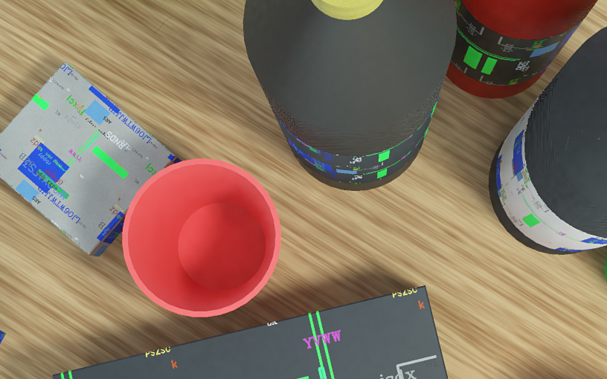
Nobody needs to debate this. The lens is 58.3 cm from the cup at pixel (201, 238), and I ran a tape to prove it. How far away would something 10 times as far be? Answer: Going by the figure you gave, it's 583 cm.
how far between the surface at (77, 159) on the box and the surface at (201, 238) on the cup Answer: I get 7.5 cm.
